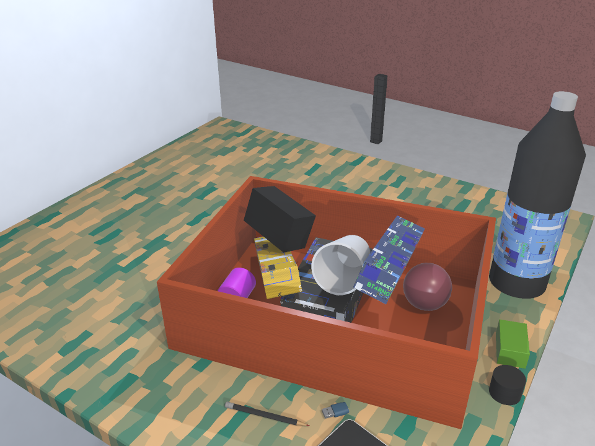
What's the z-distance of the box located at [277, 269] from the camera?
0.773 m
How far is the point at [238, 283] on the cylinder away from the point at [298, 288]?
0.118 m
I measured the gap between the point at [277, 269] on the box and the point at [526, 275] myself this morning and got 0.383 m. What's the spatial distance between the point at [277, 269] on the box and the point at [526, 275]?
0.383 m
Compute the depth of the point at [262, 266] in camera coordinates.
0.8 m
